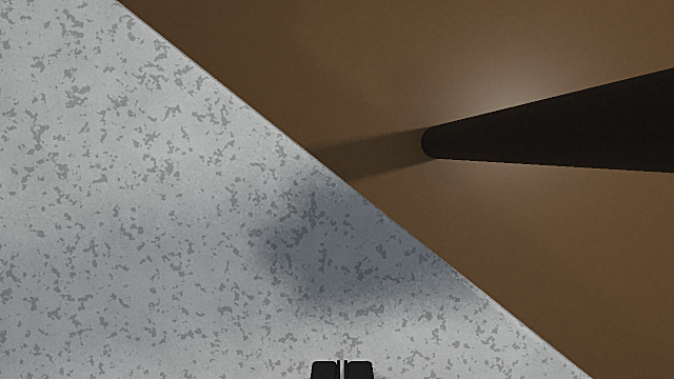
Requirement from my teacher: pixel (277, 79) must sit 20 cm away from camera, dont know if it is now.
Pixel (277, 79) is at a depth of 107.8 cm.
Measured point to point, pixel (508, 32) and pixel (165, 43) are 111.7 cm apart.
